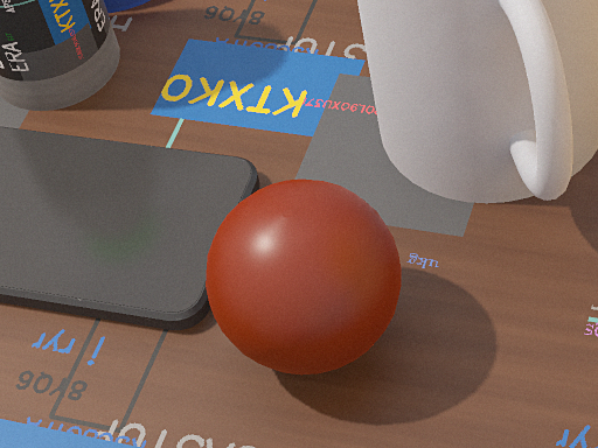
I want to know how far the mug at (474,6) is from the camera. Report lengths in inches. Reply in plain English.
The camera is 16.7 inches from the mug at (474,6).
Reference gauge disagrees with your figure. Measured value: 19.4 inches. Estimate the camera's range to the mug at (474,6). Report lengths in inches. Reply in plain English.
The answer is 19.4 inches.
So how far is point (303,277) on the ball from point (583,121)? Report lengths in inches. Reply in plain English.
Straight line: 5.3 inches.
